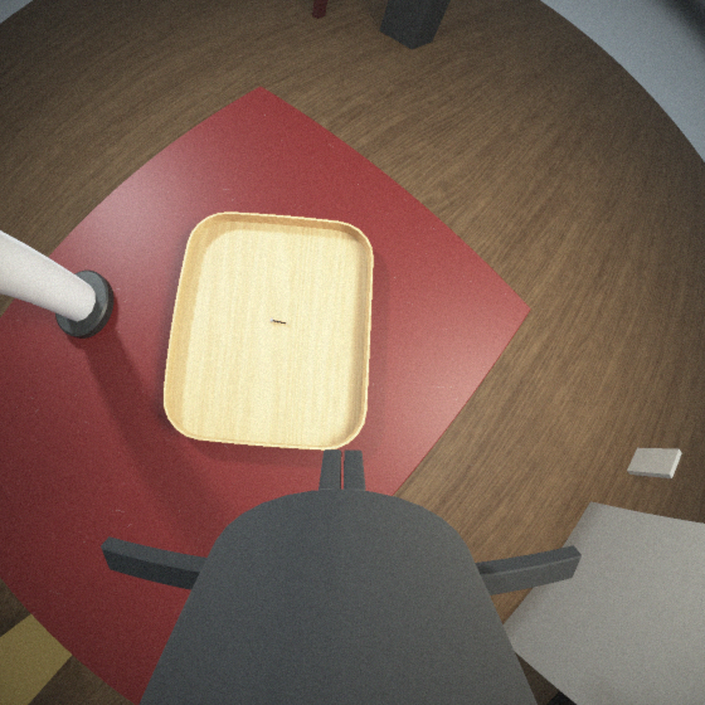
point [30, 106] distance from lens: 1.11m
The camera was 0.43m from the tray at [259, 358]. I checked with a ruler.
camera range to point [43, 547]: 0.33m
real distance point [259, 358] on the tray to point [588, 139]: 2.51m
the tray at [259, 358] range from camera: 0.43m
